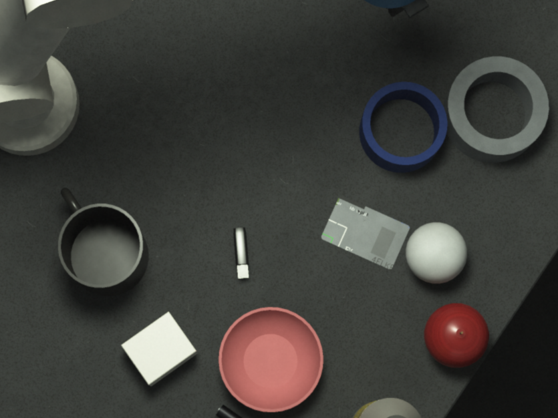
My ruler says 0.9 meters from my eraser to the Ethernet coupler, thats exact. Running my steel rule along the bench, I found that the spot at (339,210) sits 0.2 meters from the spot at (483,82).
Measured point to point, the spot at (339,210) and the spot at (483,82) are 0.2 meters apart.
